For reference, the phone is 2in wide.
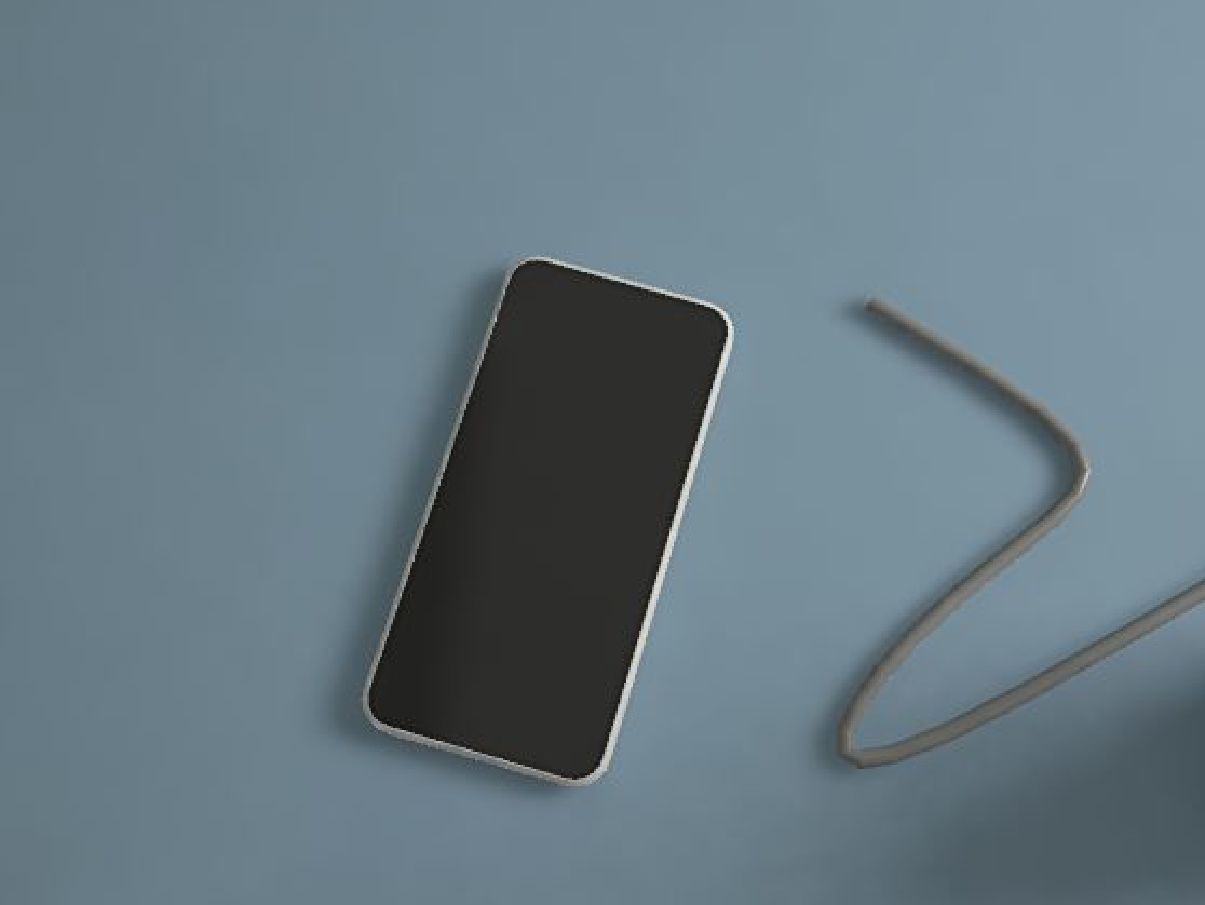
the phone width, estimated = 2in
